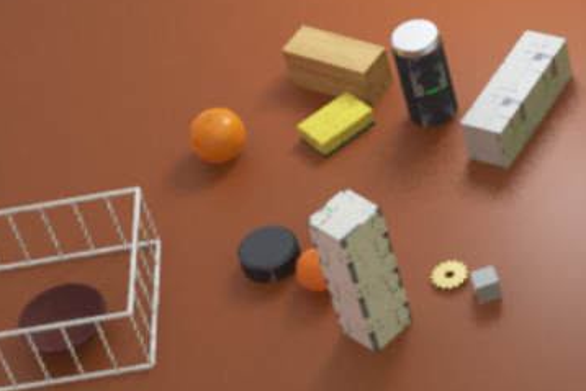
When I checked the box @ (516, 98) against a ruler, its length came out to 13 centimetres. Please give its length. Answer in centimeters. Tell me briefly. According to the information above, 13 centimetres.
